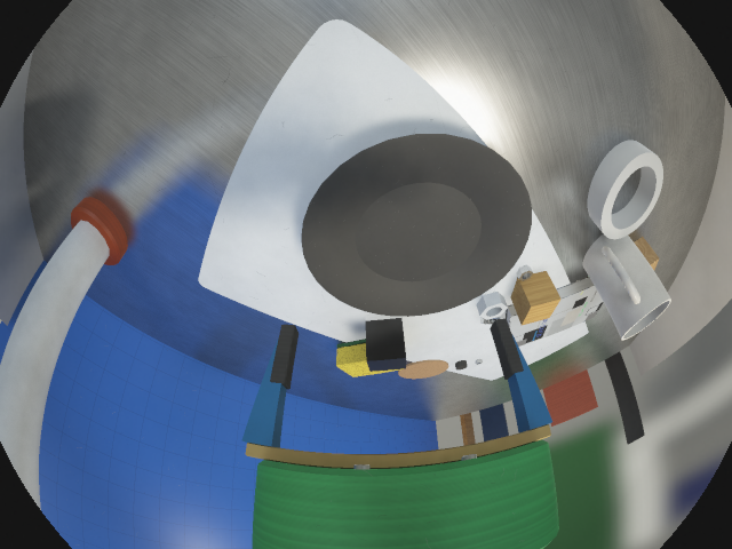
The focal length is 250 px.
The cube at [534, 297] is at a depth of 22.5 cm.
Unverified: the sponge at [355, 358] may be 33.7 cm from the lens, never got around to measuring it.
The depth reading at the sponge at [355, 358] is 32.6 cm.
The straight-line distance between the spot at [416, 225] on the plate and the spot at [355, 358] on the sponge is 21.1 cm.
